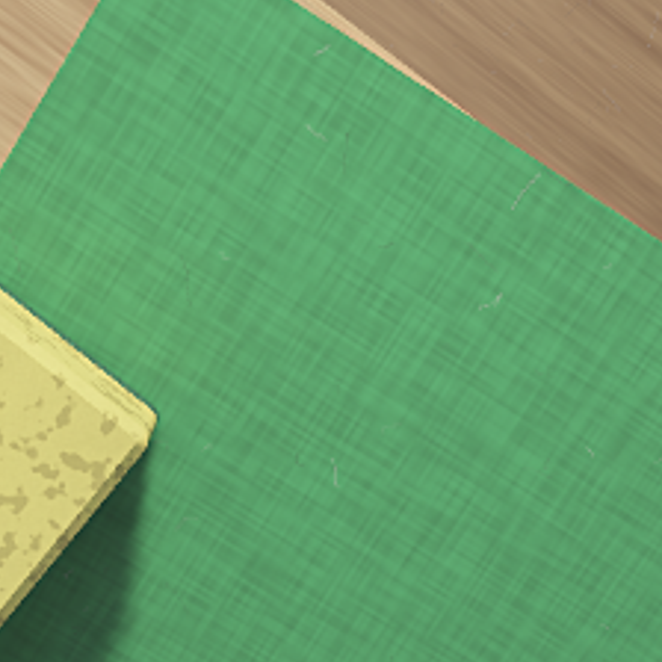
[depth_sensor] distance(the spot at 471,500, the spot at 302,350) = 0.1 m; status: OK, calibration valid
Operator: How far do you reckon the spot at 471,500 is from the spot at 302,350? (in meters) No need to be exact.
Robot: 0.1 m
